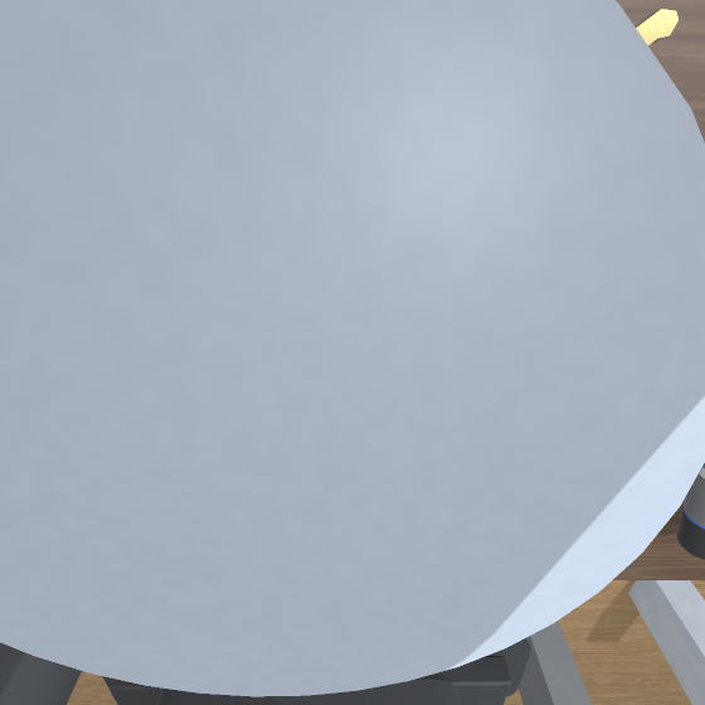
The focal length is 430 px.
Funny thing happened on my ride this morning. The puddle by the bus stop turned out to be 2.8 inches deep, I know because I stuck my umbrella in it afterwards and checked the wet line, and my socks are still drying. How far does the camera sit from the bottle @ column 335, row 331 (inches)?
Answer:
about 0.4 inches
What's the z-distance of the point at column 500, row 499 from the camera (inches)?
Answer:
about 0.6 inches
